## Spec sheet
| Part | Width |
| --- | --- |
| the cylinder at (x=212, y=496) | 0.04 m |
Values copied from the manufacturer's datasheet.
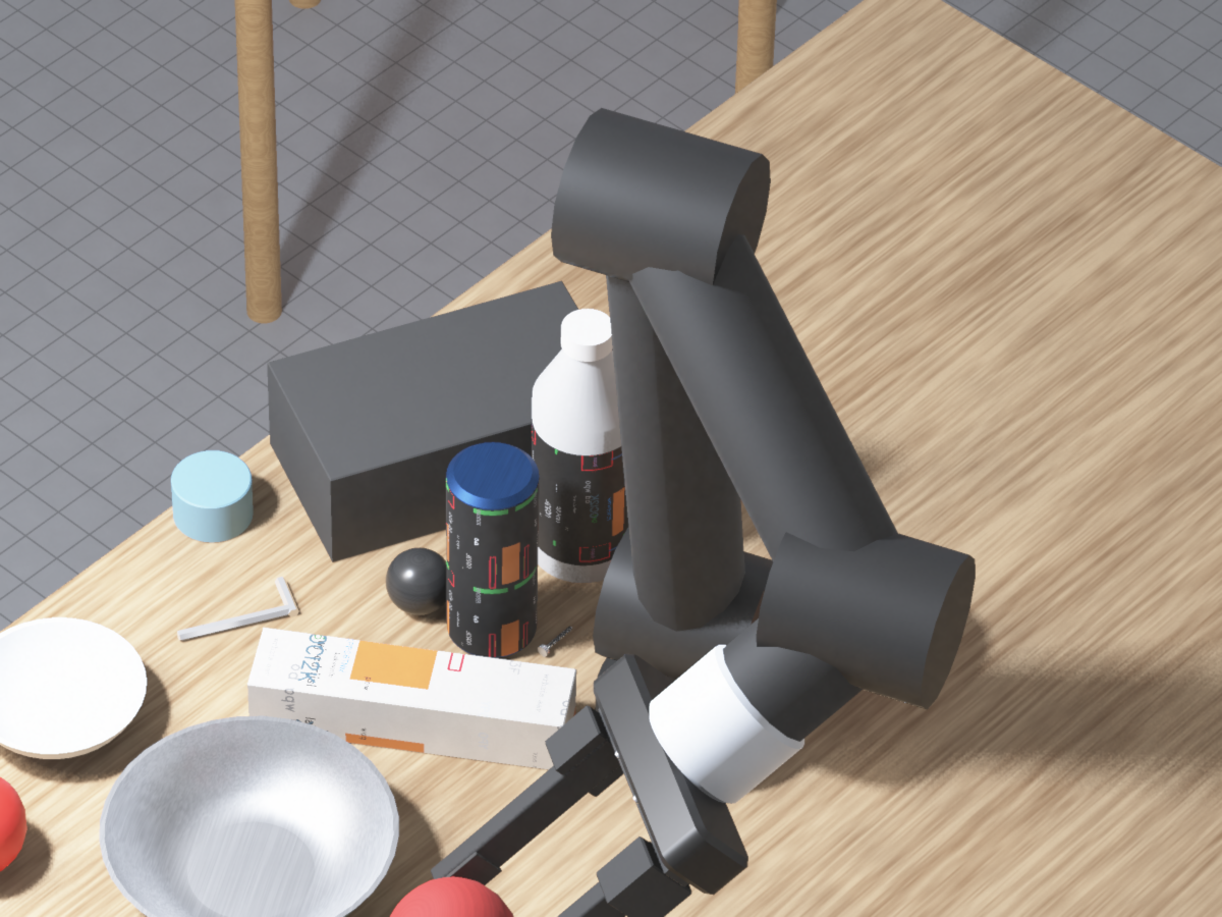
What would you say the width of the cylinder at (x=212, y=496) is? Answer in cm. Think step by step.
Real size = 4.0 cm (given)
So the width is 4.0 cm.
